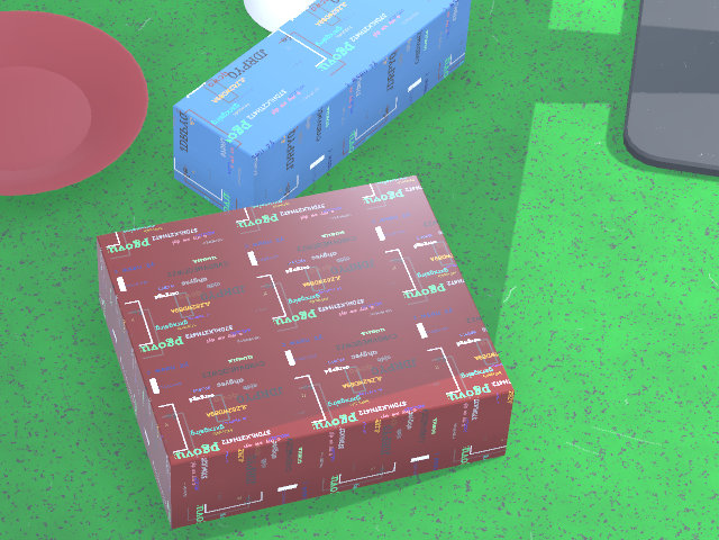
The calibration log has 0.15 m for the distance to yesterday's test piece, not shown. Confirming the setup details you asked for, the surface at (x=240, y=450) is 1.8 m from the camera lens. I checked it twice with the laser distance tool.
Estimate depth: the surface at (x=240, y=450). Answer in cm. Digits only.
180

